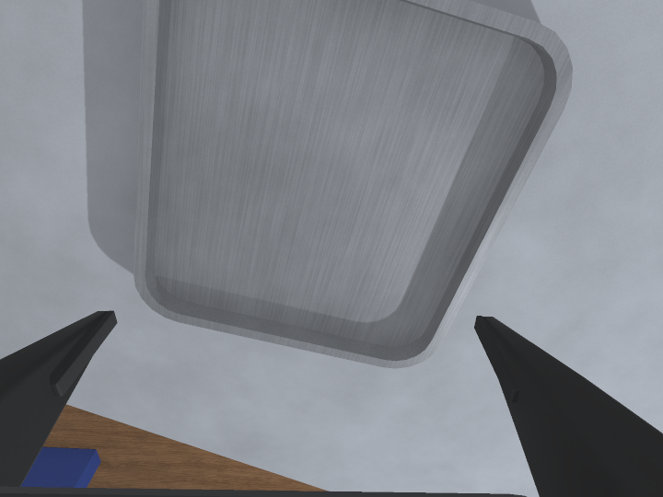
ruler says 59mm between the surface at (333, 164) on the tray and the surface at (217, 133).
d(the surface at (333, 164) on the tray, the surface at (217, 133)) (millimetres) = 59
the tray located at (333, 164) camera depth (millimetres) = 209
